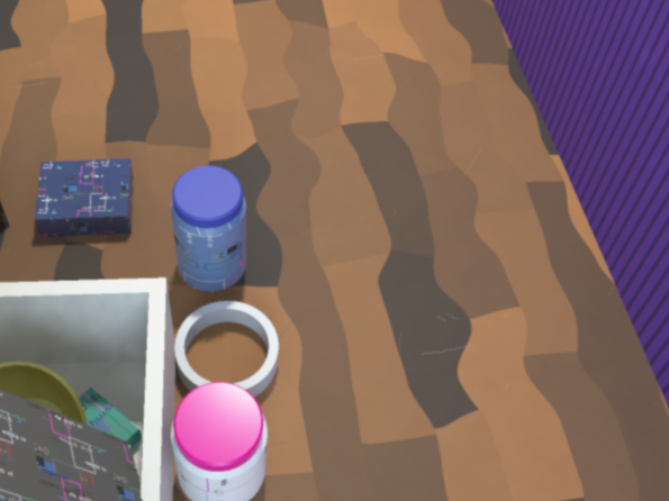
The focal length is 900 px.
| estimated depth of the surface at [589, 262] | 91.2 cm |
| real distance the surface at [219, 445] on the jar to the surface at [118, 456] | 7.7 cm |
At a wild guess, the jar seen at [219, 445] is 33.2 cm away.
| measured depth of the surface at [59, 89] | 99.4 cm |
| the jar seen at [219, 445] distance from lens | 67.2 cm |
